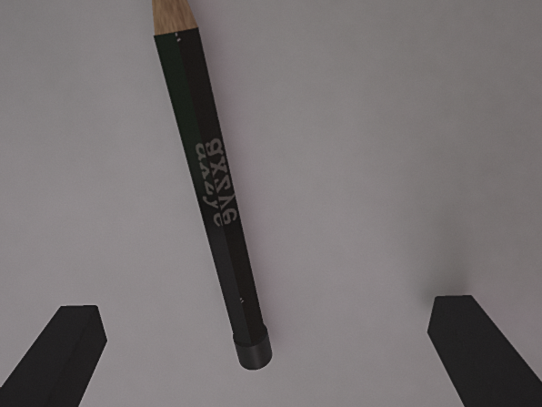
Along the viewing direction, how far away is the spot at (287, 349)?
0.12 metres

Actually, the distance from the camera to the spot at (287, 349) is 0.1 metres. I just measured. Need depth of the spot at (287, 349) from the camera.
0.1 metres

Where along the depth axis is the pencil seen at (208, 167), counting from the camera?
0.072 metres

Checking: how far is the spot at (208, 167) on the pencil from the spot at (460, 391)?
0.056 metres

